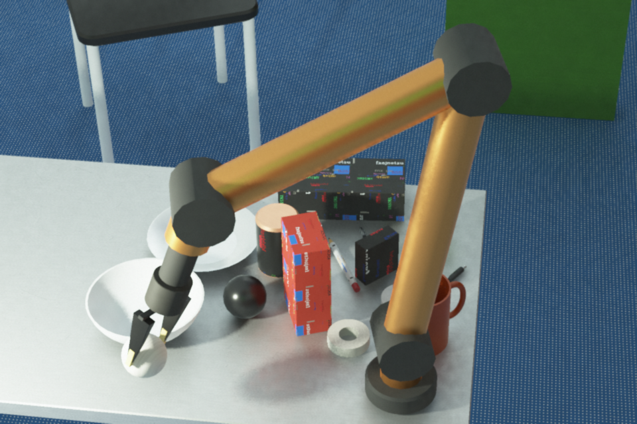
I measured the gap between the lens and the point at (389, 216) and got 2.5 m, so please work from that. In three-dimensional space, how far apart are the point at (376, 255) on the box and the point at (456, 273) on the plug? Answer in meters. 0.14 m
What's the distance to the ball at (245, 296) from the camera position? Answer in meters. That's 2.27 m.
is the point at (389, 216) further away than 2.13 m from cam Yes
